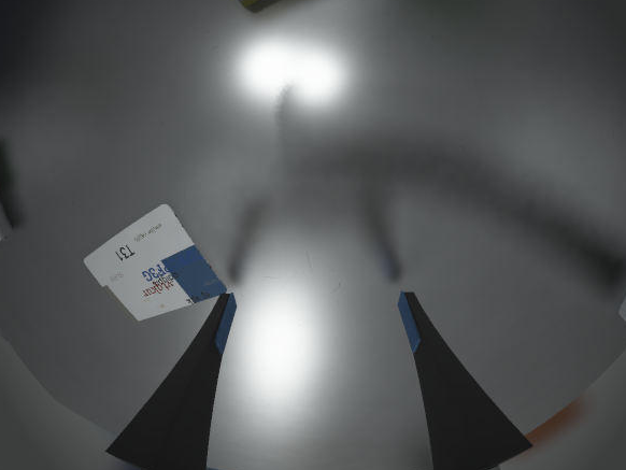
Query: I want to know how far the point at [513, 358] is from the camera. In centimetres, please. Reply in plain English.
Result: Measured from the camera, the point at [513, 358] is 18.1 centimetres away.
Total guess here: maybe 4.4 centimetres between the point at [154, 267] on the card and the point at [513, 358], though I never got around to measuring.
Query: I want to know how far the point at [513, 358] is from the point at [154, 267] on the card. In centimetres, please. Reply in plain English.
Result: A straight line from the point at [154, 267] on the card to the point at [513, 358] would be 30 centimetres long.
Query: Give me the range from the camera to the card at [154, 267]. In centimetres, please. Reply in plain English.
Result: In camera coordinates, the card at [154, 267] has a depth of 11.9 centimetres.
